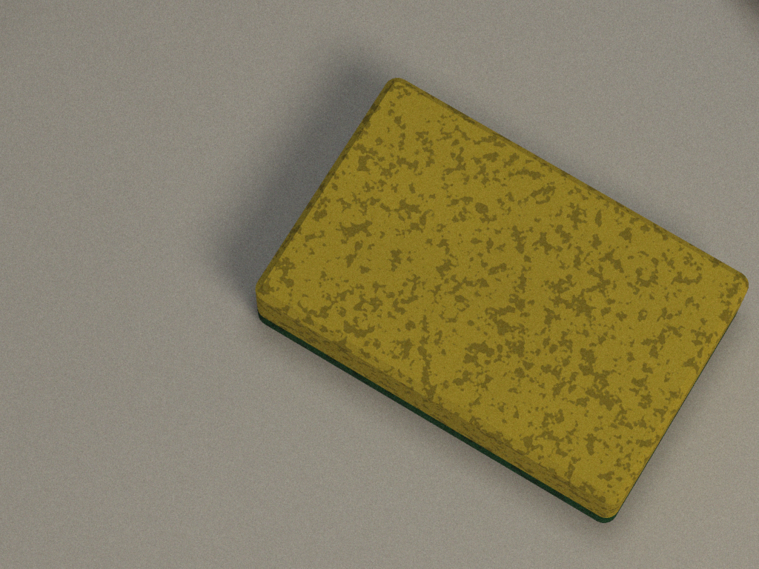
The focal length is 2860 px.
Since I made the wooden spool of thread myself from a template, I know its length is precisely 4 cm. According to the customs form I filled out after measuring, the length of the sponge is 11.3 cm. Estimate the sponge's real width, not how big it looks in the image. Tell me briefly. 7.7 cm
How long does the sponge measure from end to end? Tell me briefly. 11.3 cm end to end.
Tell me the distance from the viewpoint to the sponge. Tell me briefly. Depth: 76.1 cm.
